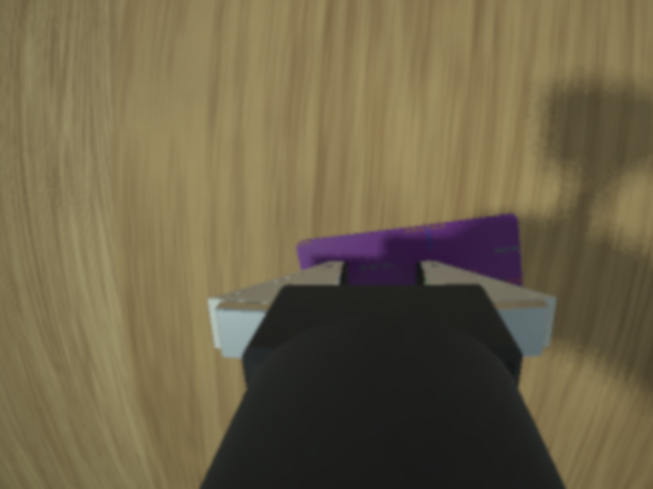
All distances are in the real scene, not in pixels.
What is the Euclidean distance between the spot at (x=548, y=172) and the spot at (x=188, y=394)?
~19 centimetres.
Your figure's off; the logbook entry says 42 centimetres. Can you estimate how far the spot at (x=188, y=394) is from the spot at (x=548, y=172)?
42 centimetres.
